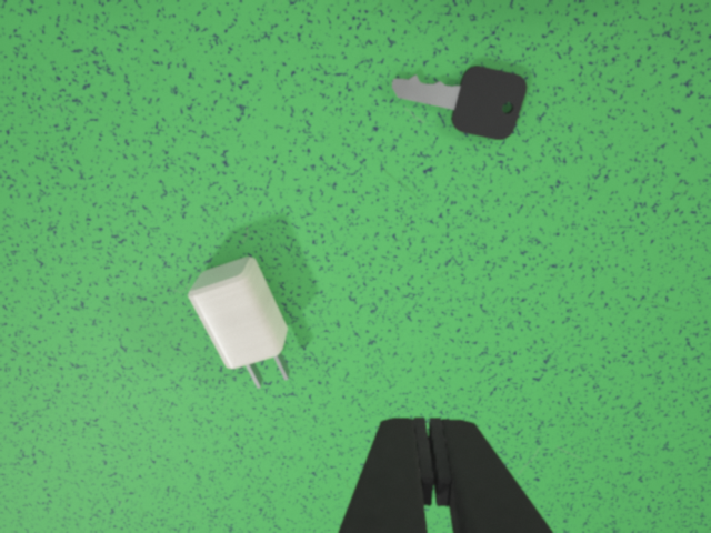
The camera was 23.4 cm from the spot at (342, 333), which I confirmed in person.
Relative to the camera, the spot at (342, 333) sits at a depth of 23.4 cm.
